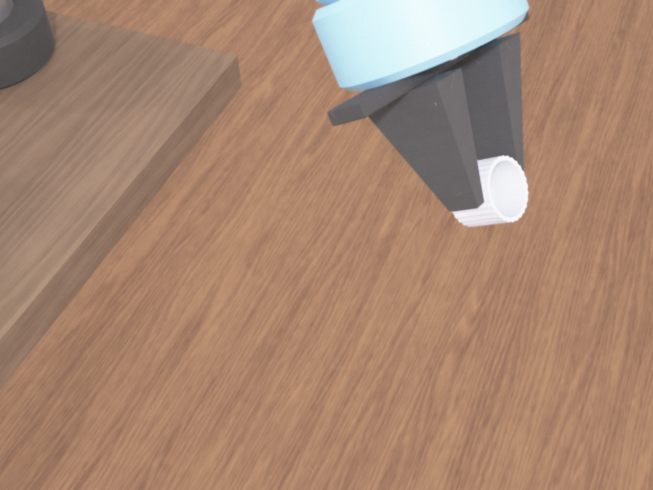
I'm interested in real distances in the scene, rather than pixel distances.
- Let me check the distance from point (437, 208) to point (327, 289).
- That's roughly 0.281 m.
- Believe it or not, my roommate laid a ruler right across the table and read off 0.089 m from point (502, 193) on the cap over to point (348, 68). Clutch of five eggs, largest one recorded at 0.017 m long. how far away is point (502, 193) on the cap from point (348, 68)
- It's 0.089 m.
